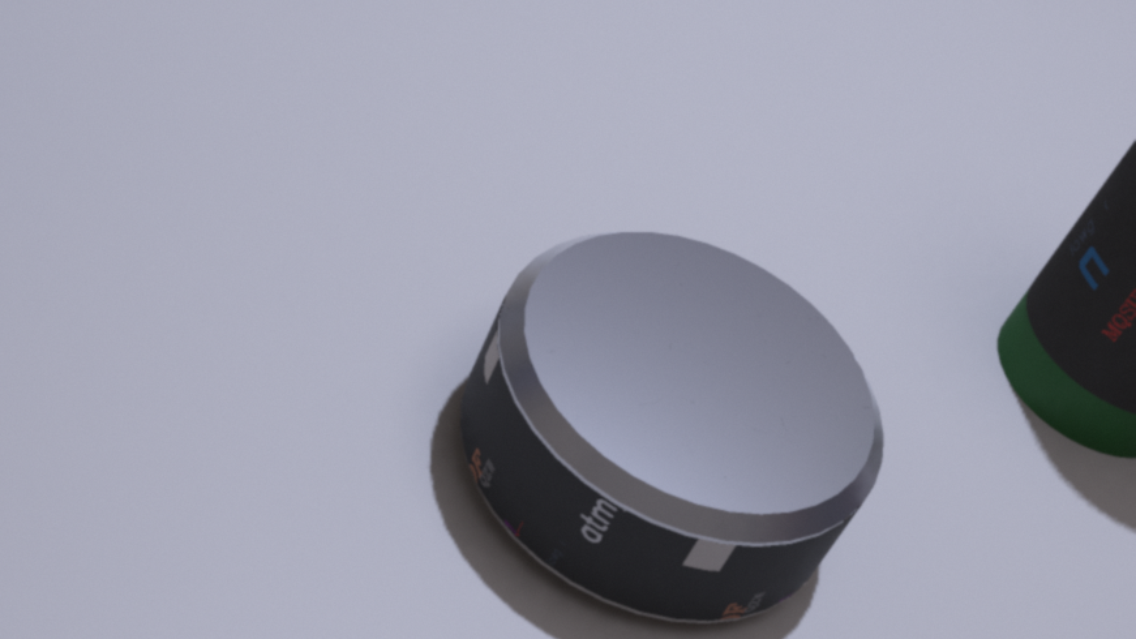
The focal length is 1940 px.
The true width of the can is 8.1 centimeters.
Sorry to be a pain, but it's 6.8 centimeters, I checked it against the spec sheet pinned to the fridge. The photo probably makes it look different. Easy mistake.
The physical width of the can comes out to 6.8 centimeters.
